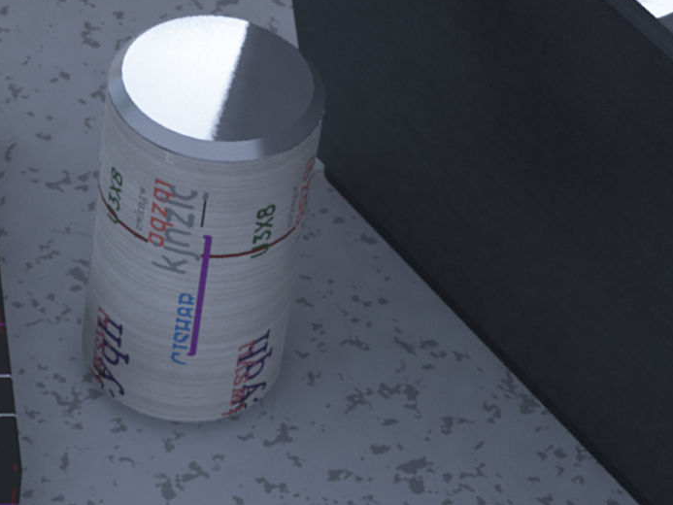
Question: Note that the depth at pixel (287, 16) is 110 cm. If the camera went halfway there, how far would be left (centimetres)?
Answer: 55 cm

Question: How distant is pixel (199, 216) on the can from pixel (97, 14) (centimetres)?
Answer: 24 cm

